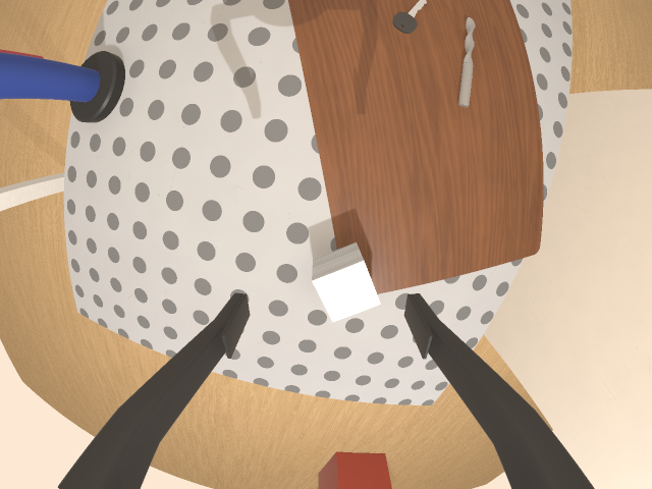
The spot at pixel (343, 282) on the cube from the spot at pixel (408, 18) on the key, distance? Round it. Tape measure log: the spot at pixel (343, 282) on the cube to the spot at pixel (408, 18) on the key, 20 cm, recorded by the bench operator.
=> 20 cm.
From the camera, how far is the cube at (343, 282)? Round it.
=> 17 cm.
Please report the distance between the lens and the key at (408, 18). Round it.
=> 14 cm.
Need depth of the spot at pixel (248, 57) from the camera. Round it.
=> 15 cm.
